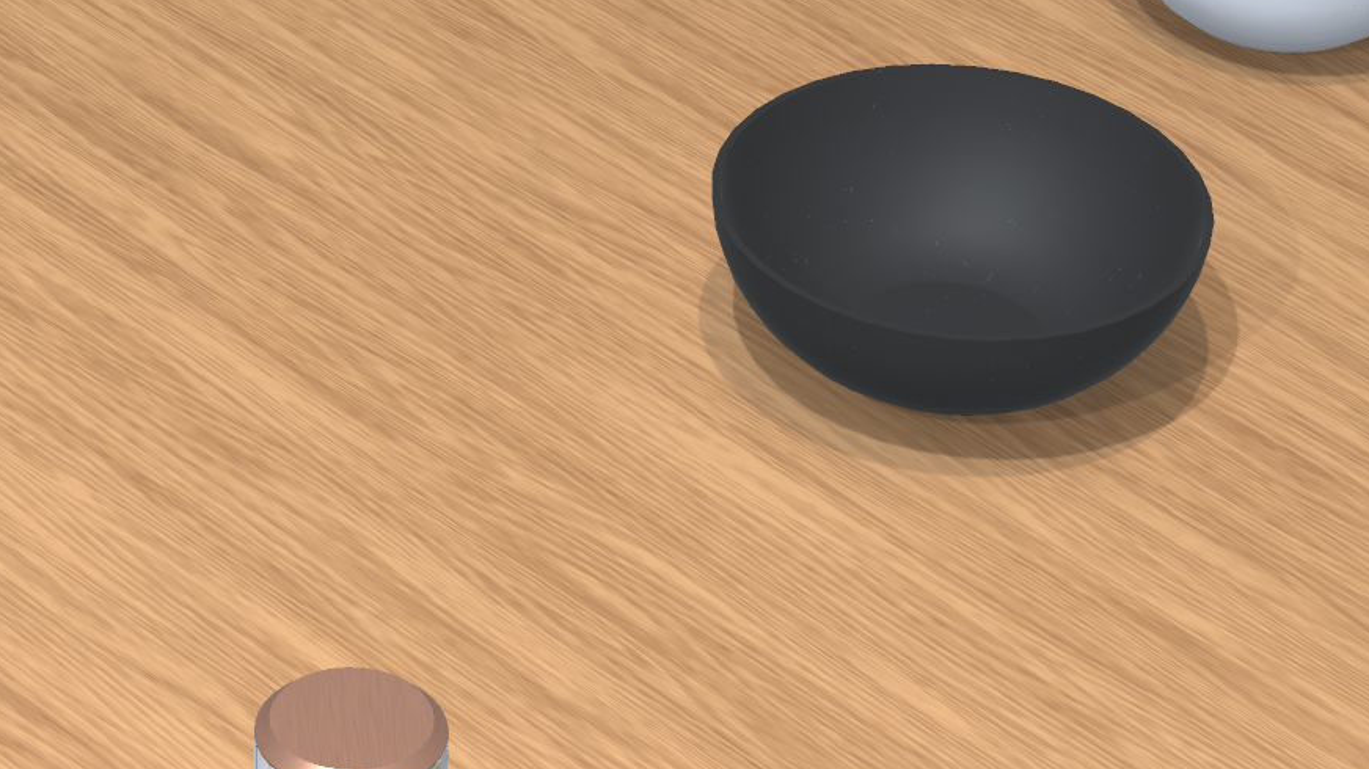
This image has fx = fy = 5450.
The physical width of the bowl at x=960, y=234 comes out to 0.6 ft.
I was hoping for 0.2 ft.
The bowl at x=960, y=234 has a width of 0.6 ft.
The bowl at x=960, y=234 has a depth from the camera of 6.3 ft.
